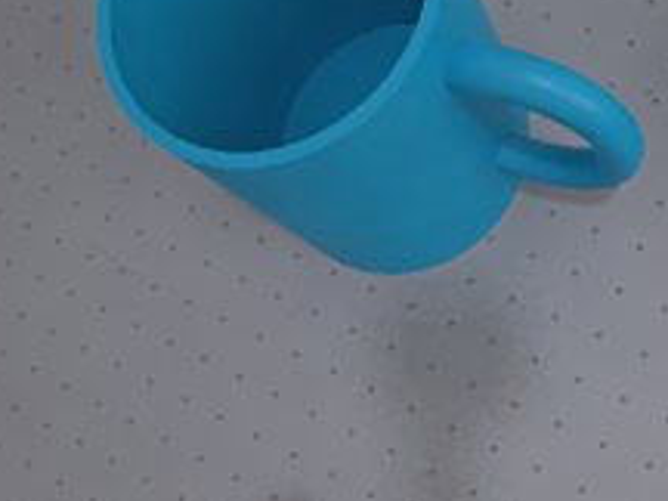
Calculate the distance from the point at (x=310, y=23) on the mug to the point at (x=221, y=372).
9.6 centimeters
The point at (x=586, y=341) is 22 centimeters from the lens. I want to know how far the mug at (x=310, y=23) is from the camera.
25.3 centimeters
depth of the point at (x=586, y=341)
22 centimeters
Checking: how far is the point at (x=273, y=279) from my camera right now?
26 centimeters
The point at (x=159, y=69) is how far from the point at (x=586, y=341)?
11.6 centimeters
